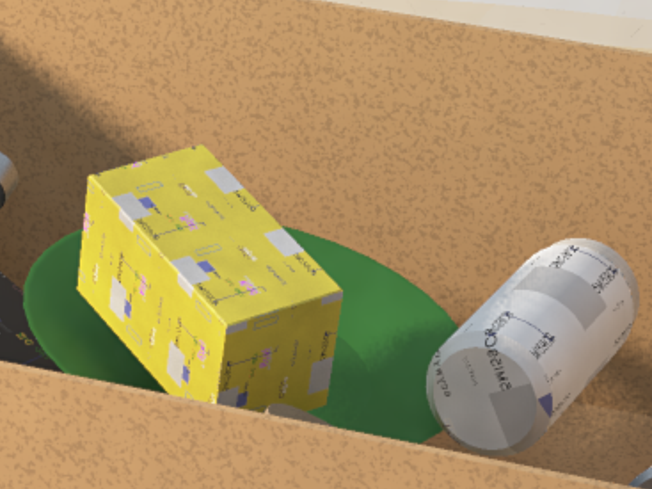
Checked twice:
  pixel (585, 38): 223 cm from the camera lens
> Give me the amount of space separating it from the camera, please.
223 cm
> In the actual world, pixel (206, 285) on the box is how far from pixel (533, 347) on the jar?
15 cm
